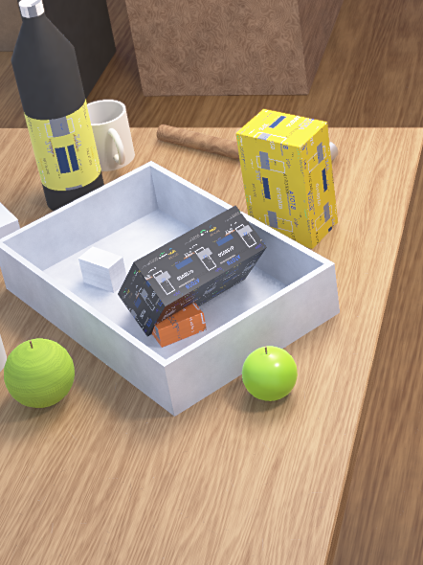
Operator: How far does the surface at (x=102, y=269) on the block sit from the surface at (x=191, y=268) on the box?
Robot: 0.17 metres
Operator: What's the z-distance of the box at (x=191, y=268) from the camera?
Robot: 1.67 metres
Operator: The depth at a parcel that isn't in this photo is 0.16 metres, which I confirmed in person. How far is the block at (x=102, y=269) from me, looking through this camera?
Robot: 1.79 metres
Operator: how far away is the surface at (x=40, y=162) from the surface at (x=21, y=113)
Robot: 2.06 metres
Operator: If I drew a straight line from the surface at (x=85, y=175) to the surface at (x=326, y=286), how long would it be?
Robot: 0.46 metres
